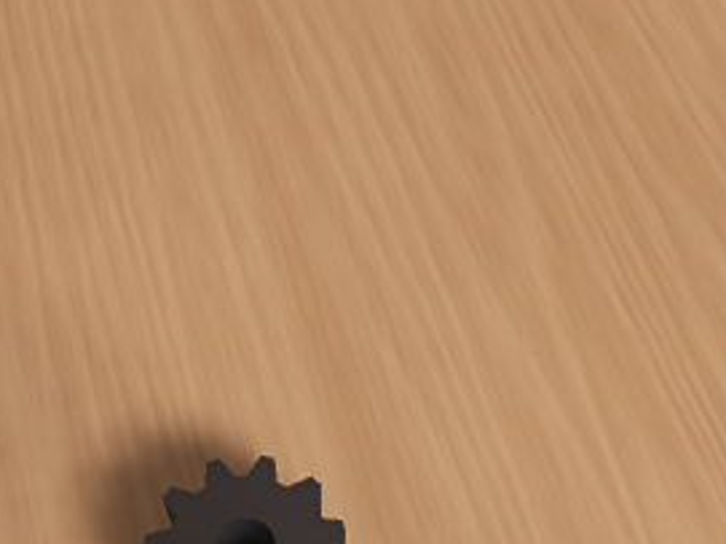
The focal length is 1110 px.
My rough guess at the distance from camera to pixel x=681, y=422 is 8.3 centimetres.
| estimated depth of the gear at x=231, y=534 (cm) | 18.8 |
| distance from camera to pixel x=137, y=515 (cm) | 20 |
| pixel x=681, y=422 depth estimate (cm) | 21.5 |
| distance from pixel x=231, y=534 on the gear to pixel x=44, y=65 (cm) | 12.9 |
